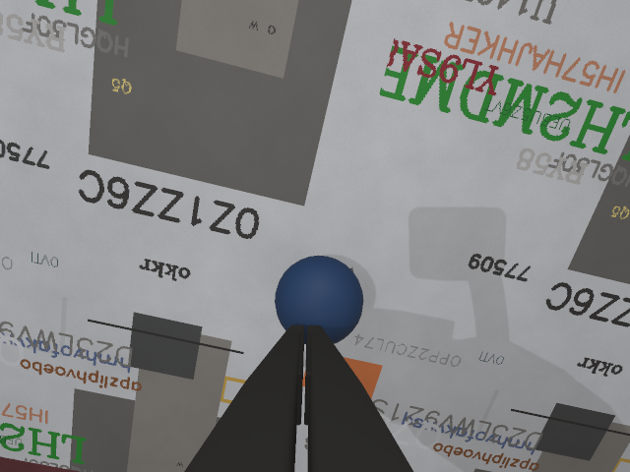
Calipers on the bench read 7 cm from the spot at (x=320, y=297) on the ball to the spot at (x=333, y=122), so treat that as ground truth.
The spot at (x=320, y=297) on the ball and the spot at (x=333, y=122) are 7 cm apart.
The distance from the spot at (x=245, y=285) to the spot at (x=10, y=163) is 11 cm.
